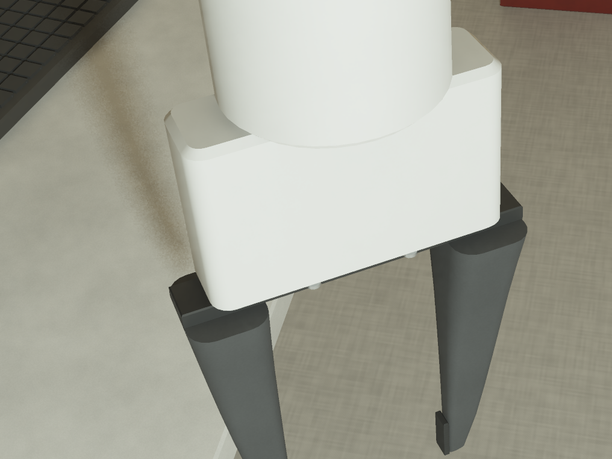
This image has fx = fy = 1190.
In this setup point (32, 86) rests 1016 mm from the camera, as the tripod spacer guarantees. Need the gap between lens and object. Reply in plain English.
1016 mm, as you mentioned.
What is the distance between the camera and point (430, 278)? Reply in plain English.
That's 1809 mm.
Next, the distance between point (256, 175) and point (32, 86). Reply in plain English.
I get 672 mm.
